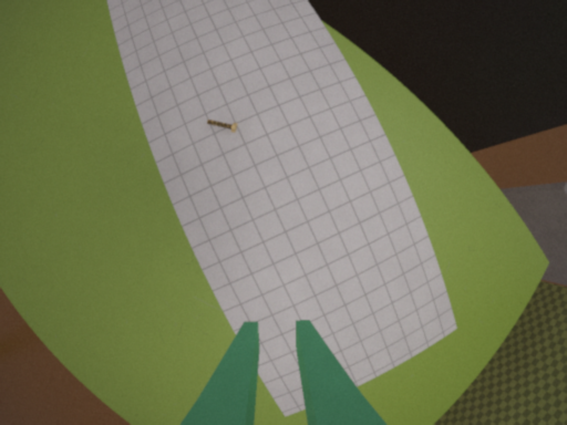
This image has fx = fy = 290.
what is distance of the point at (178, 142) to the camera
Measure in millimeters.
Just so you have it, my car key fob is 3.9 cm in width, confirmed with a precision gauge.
Approximately 265 millimetres.
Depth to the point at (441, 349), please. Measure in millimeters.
Approximately 278 millimetres.
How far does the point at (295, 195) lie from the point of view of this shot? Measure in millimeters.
Approximately 270 millimetres.
